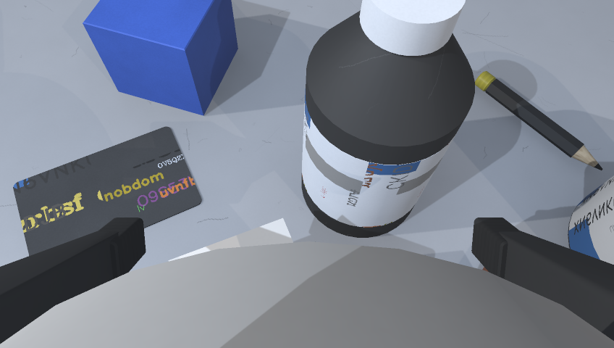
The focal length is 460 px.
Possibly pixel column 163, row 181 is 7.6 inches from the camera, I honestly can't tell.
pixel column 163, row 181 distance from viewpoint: 9.7 inches
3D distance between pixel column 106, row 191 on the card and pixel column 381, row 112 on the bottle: 6.3 inches
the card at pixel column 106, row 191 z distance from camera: 9.5 inches
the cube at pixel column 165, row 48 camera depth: 8.7 inches
